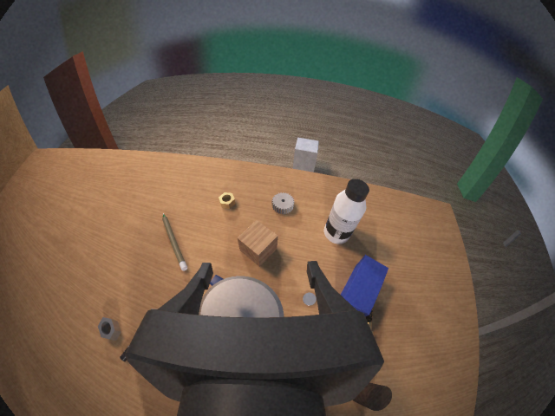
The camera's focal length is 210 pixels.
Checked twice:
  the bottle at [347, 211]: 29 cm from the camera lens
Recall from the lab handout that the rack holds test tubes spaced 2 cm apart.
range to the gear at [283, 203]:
39 cm
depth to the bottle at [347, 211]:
29 cm
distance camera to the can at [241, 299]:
18 cm
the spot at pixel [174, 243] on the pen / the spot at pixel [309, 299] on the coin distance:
24 cm
